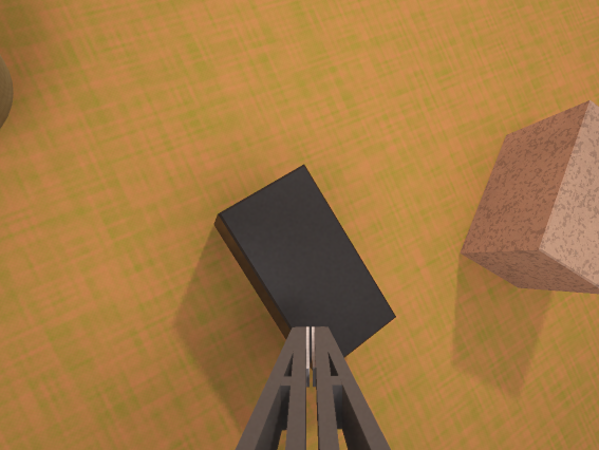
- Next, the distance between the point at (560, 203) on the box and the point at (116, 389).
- 22.7 cm
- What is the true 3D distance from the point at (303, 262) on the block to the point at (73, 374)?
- 11.6 cm
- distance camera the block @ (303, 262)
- 15.6 cm
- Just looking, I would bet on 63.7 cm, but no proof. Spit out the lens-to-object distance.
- 15.6 cm
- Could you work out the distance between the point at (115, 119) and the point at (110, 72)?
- 2.4 cm
